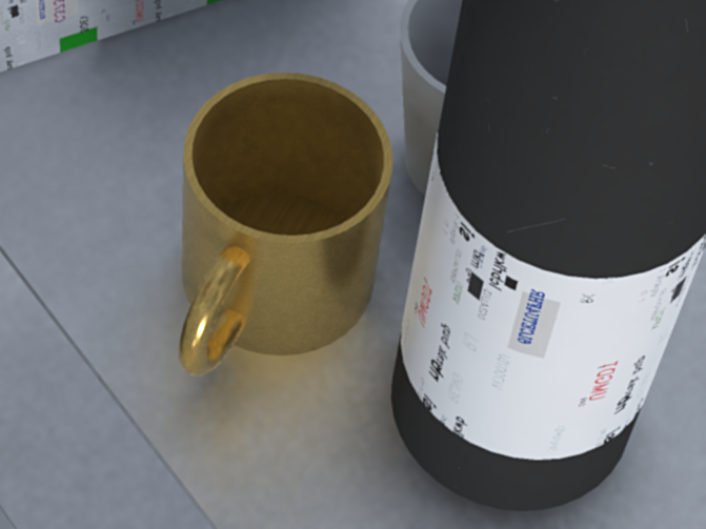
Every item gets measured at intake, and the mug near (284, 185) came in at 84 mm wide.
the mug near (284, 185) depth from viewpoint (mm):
939
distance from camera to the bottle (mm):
659
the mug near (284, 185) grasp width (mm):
84
